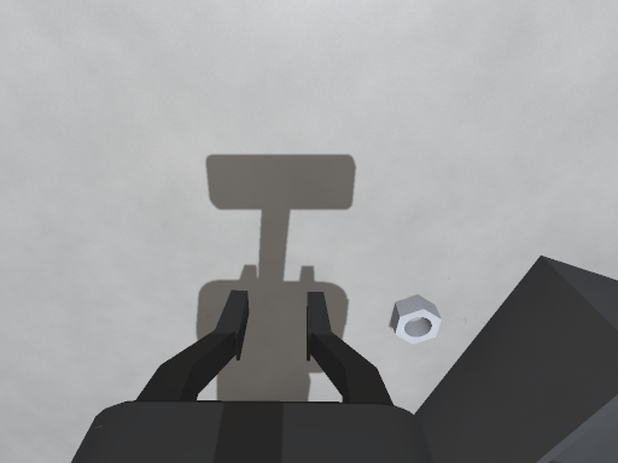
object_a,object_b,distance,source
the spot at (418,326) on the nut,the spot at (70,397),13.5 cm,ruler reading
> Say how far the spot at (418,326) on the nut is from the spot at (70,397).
13.5 cm
